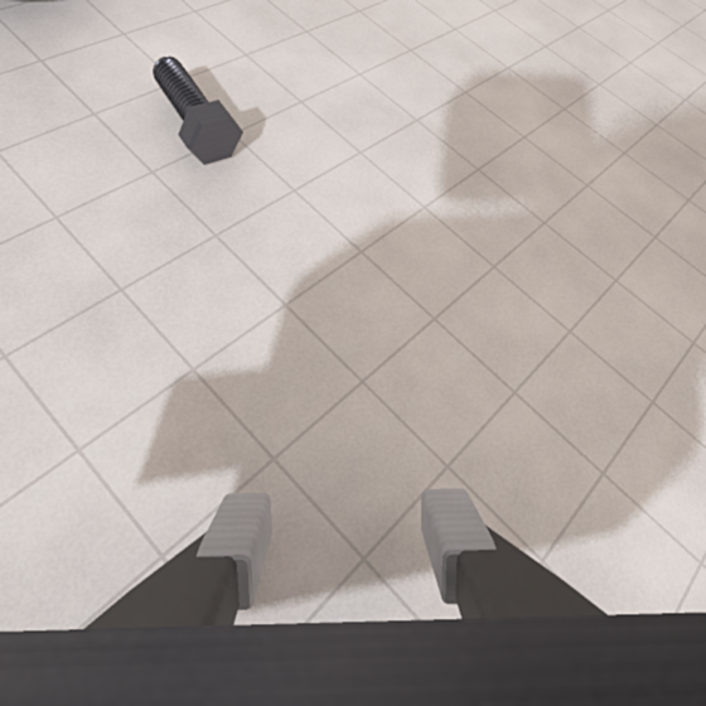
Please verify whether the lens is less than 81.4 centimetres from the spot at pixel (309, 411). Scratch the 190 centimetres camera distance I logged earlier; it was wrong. Yes
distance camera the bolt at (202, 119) 13.2 centimetres
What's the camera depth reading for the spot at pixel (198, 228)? 13.5 centimetres
